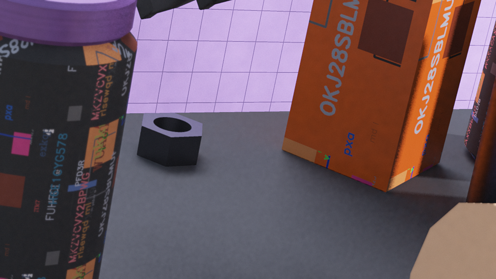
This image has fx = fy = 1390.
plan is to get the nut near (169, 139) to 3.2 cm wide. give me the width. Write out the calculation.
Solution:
Distance from the camera ≈ 73.1 cm
Opposite edges: (140, 134), (200, 144)
Size in the image = sqrt((200 - 140)^2 + (144 - 134)^2) = 61 px
Physical size = distance from the camera * size in the image / focal length = 73.1 * 61 / 1390 = 3.2 cm
